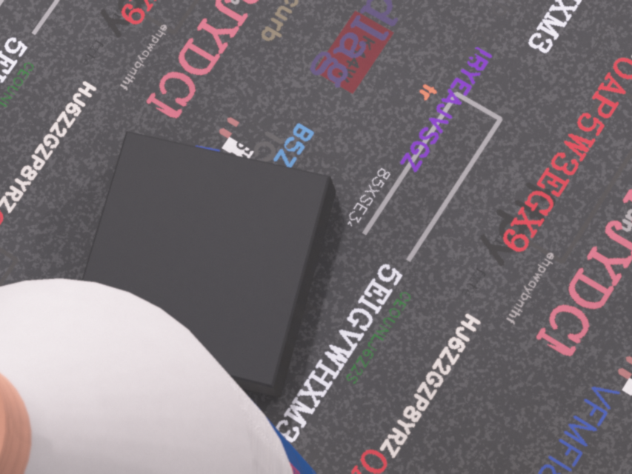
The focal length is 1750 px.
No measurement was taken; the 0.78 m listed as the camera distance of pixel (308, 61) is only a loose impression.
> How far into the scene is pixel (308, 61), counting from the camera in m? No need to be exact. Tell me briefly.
0.63 m from the camera.
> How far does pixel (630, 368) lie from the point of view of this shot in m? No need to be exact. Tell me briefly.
Maybe 0.59 m.
